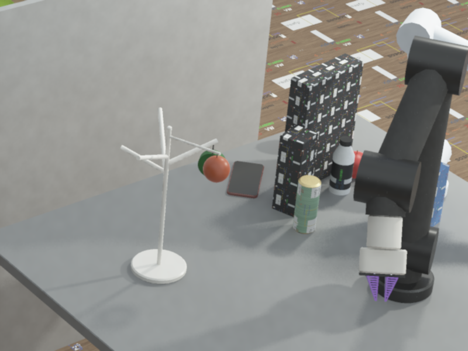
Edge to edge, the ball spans 0.05 m.
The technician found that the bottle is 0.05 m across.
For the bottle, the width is 0.05 m.
